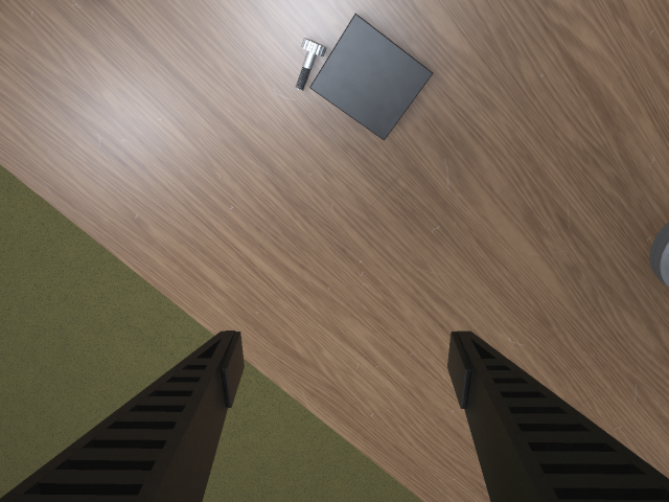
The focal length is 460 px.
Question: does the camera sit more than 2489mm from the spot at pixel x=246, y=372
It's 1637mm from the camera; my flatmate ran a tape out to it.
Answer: nope

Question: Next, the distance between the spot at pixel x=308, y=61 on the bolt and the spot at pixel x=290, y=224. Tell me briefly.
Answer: 149mm

